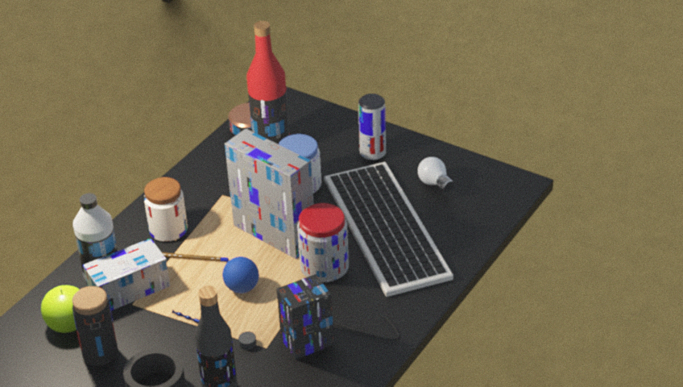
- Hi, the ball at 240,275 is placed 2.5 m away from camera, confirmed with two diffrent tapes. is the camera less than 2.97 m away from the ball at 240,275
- Yes
